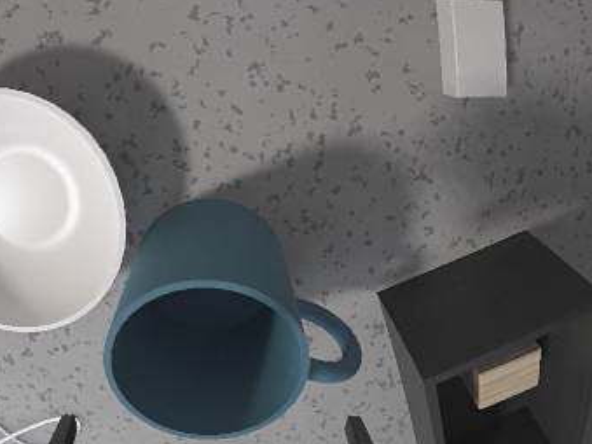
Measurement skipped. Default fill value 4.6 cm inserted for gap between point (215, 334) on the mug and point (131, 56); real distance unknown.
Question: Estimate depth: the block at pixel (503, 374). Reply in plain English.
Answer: The z-distance from the camera to the block at pixel (503, 374) is 24.8 cm.

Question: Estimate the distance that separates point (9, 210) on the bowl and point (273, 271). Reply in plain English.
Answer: In the real scene, point (9, 210) on the bowl and point (273, 271) are separated by 14.8 cm, point to point.

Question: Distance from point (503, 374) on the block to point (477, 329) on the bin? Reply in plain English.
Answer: Between point (477, 329) on the bin and point (503, 374) on the block, the distance is 6.4 cm.

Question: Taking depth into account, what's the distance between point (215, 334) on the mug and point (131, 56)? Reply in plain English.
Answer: The Euclidean distance from point (215, 334) on the mug to point (131, 56) measures 15.7 cm.

